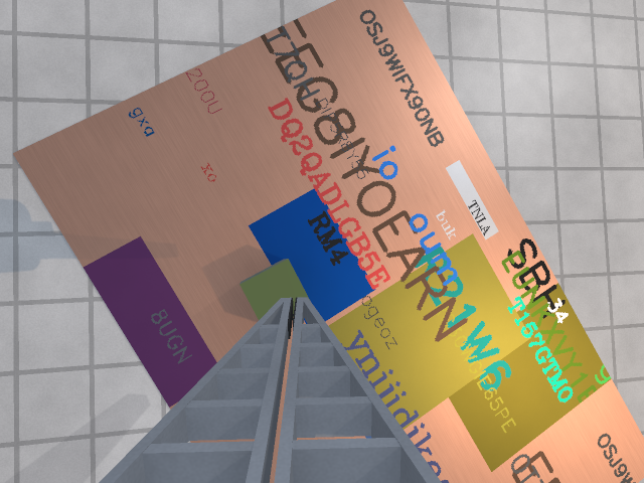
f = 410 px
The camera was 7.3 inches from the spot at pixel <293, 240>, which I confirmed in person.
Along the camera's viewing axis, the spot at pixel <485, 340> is 7.9 inches out.
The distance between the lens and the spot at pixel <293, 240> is 7.3 inches.
